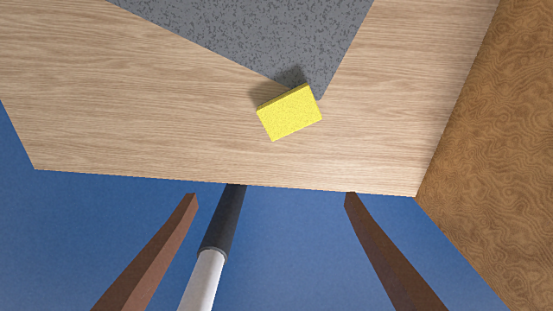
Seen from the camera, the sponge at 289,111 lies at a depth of 40.8 centimeters.
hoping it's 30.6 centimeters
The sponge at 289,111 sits 40.8 centimeters from the camera.
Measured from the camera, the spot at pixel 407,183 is 51.3 centimeters away.
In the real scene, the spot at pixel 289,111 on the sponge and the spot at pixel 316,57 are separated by 11.1 centimeters, point to point.
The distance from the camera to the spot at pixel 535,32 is 30.4 centimeters.
